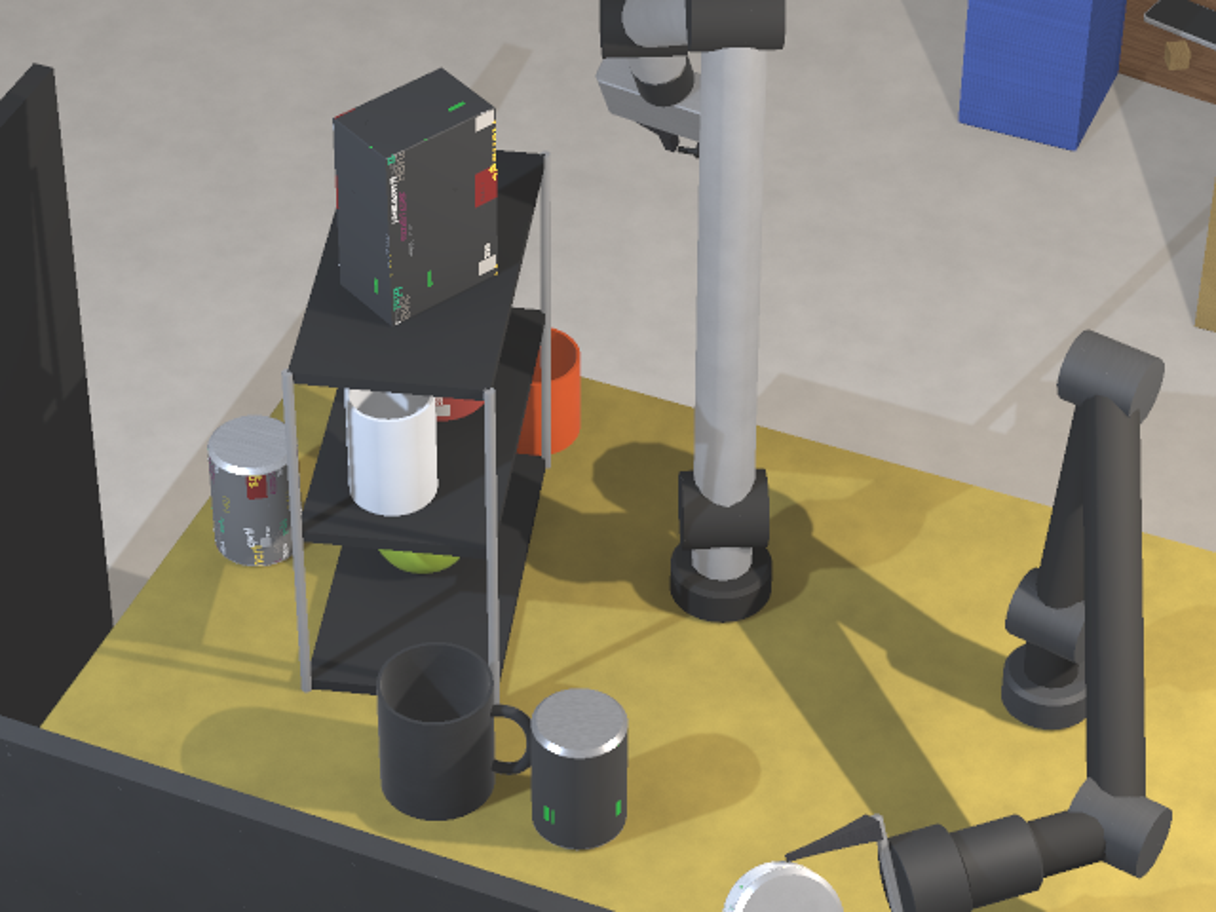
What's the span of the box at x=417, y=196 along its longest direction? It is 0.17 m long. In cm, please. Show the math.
True span ≈ 17.0 cm (your figure)
So the length is 17.0 cm.
